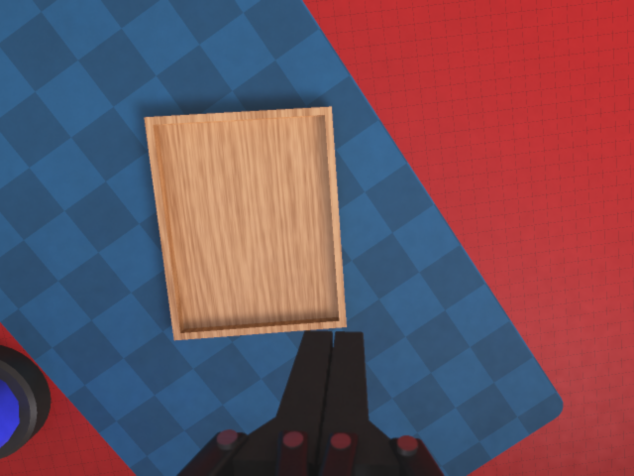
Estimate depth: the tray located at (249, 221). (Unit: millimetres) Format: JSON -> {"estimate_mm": 361}
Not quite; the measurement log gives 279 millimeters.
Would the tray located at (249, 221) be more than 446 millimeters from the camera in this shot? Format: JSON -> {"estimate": false}
